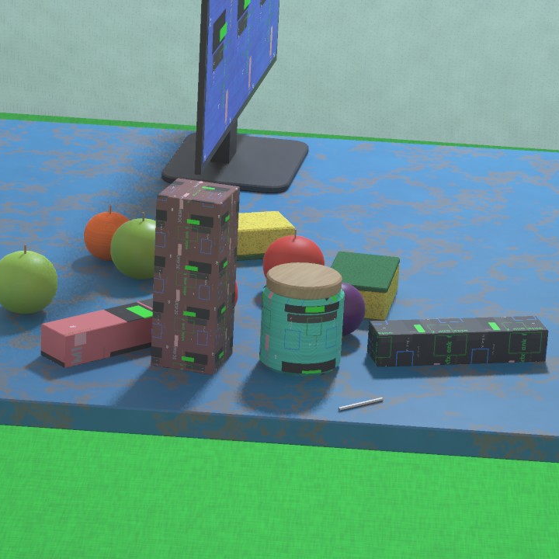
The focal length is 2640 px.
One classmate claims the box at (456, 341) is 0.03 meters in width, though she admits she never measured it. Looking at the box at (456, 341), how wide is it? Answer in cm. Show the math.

Depth ≈ 288.7 cm
Edges: (456, 318), (458, 363)
Apparent size = √((458 - 456)² + (363 - 318)²) = 45 px
Real size = depth × apparent size / focal length = 288.7 × 45 / 2640 = 4.9 cm
